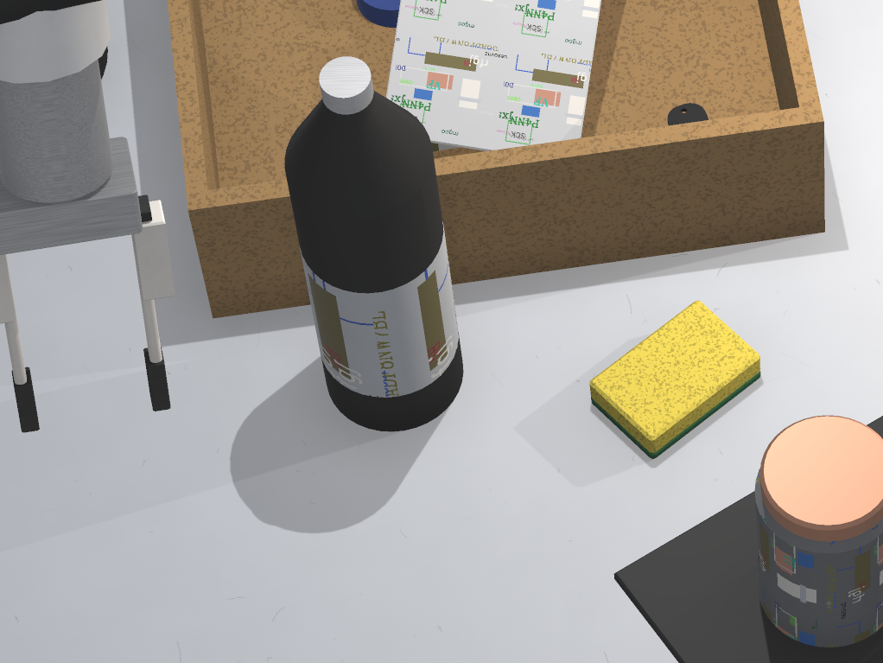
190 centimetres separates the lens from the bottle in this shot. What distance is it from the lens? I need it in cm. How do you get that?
Depth = 190.0 cm (given)
So the depth is 190.0 cm.
